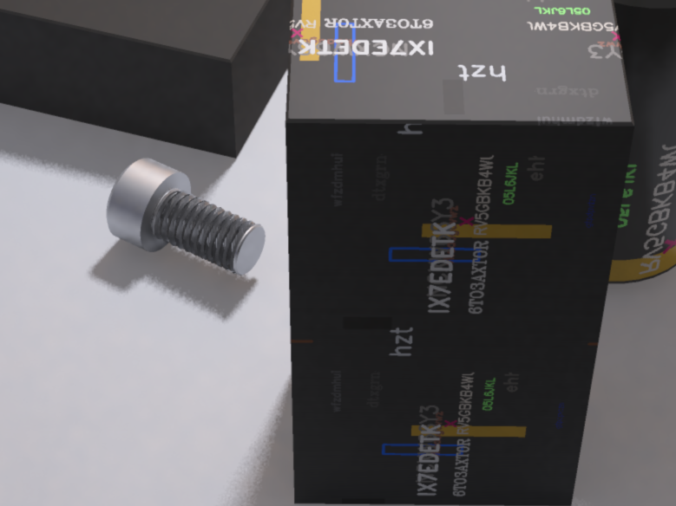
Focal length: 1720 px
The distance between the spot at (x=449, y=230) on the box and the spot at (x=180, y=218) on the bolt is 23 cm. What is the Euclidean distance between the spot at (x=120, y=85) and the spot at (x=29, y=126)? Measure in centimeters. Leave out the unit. 6.1
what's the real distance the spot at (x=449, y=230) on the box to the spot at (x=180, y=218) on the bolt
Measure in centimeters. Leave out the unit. 23
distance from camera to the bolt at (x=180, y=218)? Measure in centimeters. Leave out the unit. 82
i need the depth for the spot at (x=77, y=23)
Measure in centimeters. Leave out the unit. 86.7
